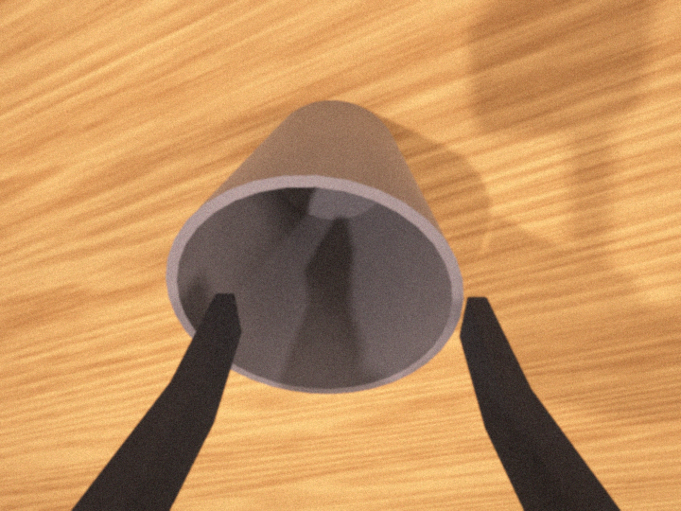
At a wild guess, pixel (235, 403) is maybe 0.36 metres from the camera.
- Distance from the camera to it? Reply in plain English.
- Depth: 0.311 metres.
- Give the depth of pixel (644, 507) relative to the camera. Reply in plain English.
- It's 0.379 metres away.
